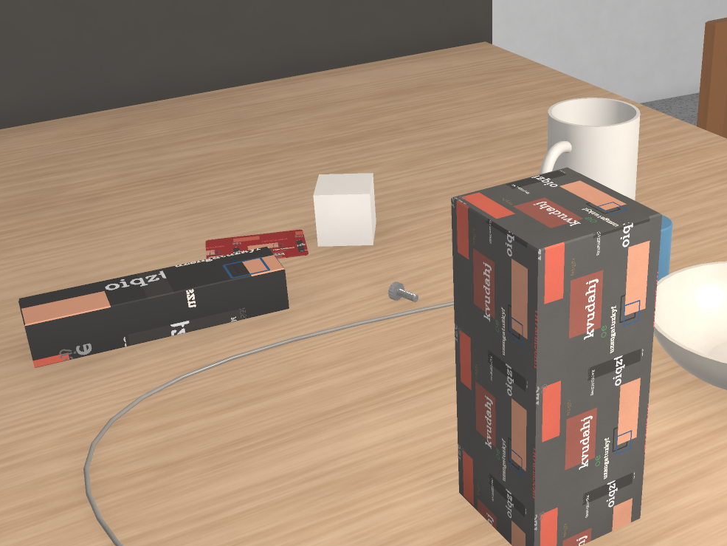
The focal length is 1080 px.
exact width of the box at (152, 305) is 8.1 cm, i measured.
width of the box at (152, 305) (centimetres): 8.1
